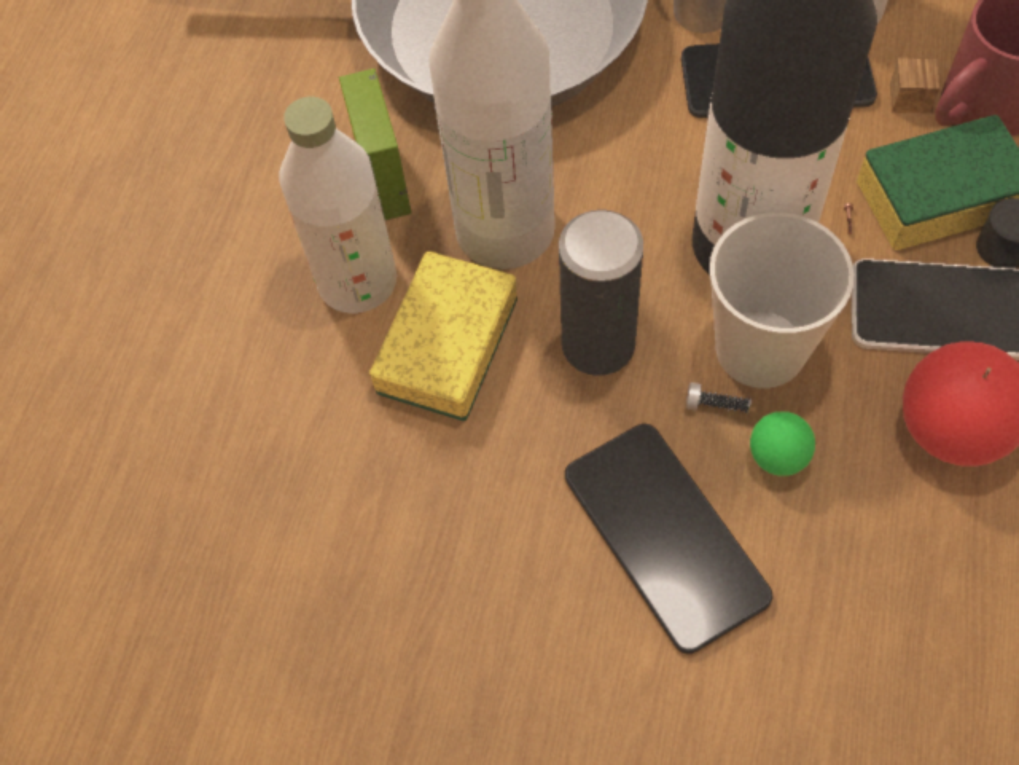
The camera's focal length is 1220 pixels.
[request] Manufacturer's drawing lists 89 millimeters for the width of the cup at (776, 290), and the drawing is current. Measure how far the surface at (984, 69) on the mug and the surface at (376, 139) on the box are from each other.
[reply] Going straight from the surface at (984, 69) on the mug to the surface at (376, 139) on the box covers 449 millimeters.
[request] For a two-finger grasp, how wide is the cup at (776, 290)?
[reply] Edge to edge, the cup at (776, 290) spans 89 millimeters.
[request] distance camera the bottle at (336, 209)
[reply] The camera is separated from the bottle at (336, 209) by 801 millimeters.
